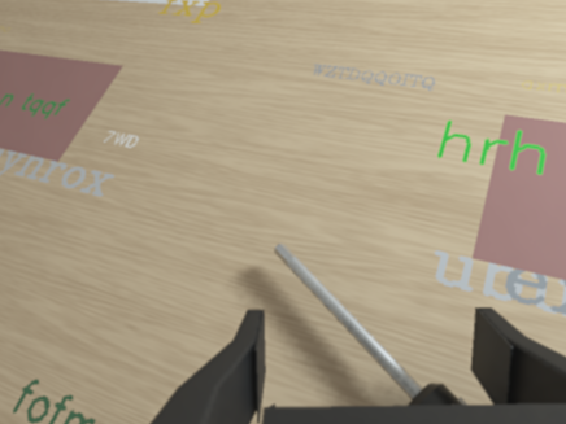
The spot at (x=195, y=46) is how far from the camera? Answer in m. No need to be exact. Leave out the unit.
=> 0.31
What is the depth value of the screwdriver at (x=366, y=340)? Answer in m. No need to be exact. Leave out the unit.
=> 0.18
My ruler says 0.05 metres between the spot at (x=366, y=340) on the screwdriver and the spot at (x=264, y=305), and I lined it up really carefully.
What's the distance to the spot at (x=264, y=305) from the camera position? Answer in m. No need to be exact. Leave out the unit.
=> 0.2
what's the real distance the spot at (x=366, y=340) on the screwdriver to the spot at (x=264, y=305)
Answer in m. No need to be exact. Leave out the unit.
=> 0.05
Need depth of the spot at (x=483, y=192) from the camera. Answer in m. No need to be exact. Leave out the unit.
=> 0.2
